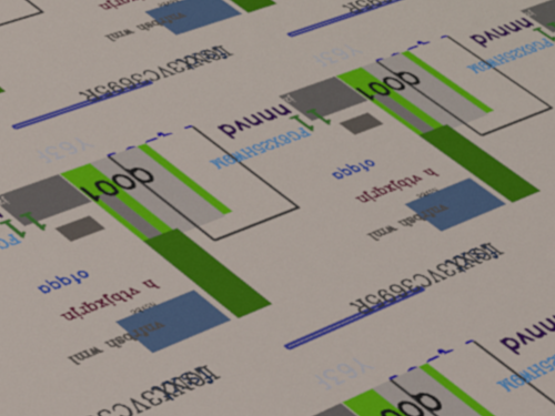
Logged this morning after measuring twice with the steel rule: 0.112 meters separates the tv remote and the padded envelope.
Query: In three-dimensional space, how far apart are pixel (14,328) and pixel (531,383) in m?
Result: 0.069 meters
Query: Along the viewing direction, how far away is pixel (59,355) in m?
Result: 0.341 meters
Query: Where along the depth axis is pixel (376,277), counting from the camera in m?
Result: 0.37 meters
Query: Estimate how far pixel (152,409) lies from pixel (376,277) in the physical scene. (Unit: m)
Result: 0.047 meters
